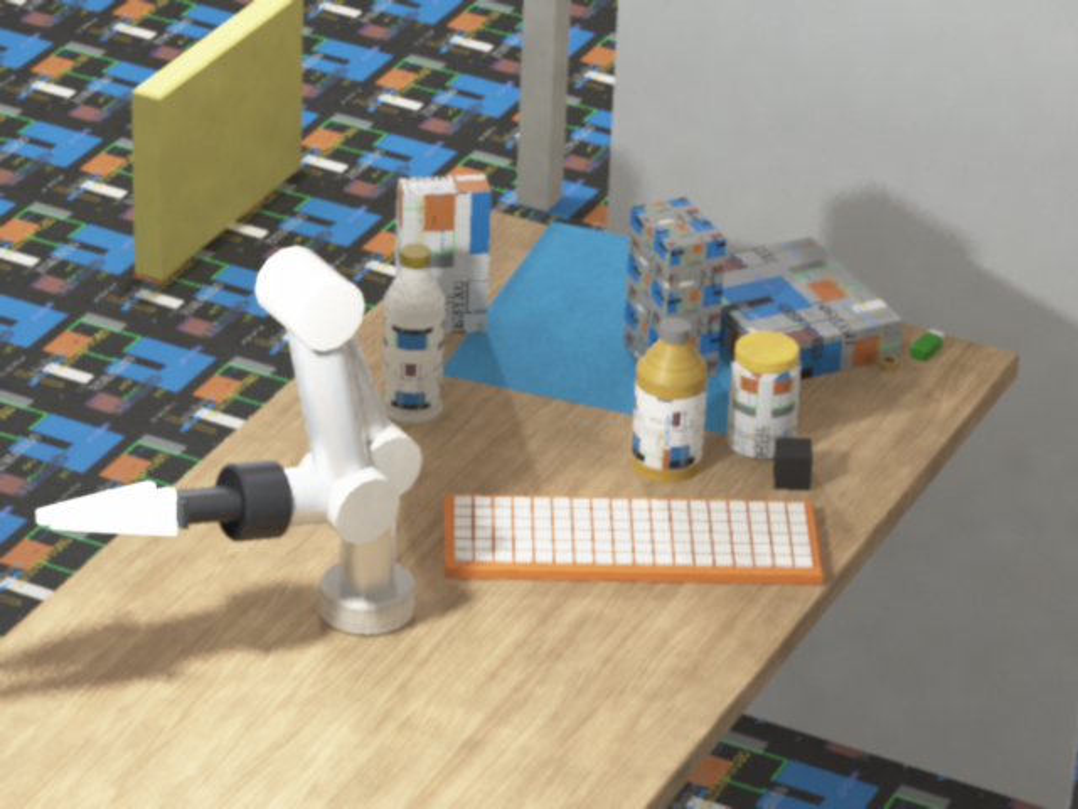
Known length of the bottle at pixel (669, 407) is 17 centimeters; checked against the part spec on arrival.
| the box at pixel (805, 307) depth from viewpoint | 440 centimeters |
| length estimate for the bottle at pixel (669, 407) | 17 centimeters |
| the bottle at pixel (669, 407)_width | 7 centimeters |
